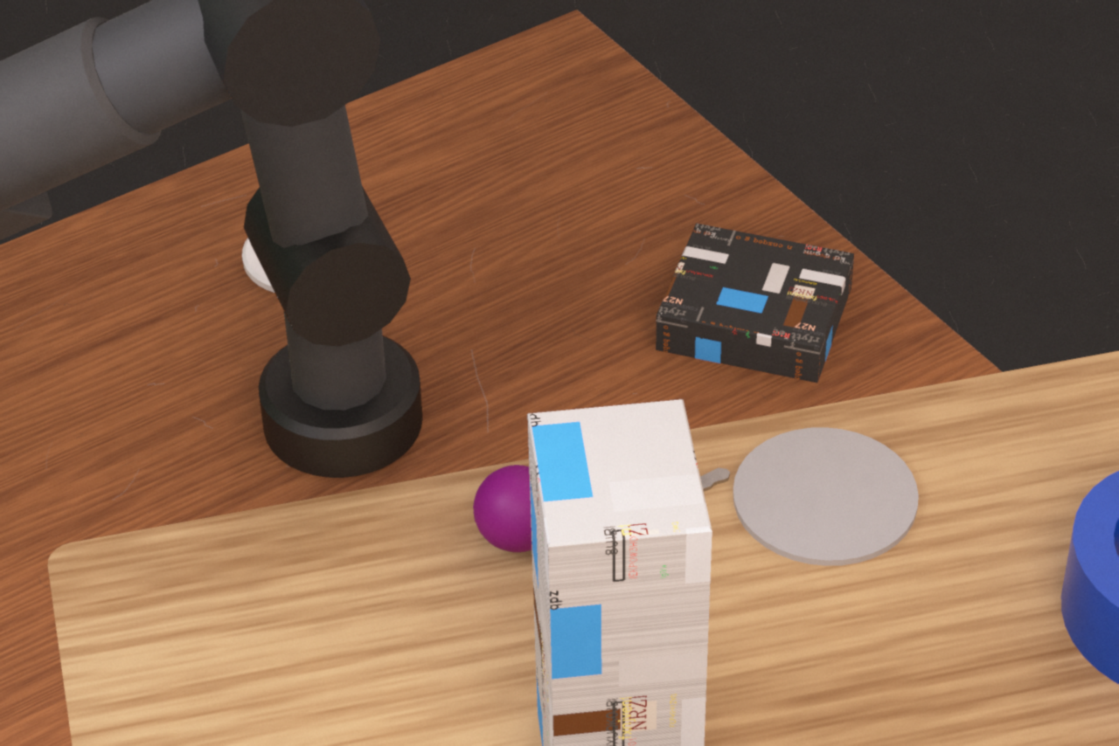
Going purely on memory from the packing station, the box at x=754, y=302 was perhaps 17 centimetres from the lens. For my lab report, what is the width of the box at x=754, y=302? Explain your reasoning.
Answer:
Distance from the camera: about 138.0 cm
Edges: (670, 284), (839, 319)
Size in pixels = sqrt((839 - 670)^2 + (319 - 284)^2) = 173 px
Focal length: about 2610 px
Real size = distance from the camera * size in pixels / focal length = 138.0 * 173 / 2610 = 9.1 cm
